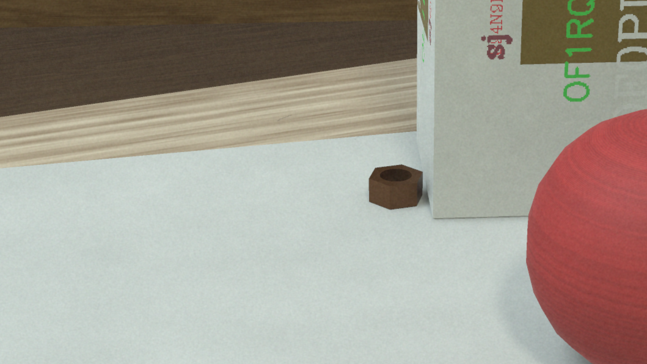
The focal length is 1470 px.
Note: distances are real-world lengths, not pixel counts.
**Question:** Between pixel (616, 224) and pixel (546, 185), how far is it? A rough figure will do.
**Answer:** 1 inch

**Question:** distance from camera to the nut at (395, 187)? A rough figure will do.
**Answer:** 19 inches

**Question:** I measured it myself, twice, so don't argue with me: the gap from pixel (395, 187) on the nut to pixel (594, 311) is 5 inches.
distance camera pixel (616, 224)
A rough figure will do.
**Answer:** 13 inches

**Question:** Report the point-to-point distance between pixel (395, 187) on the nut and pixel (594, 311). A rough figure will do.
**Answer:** 5 inches

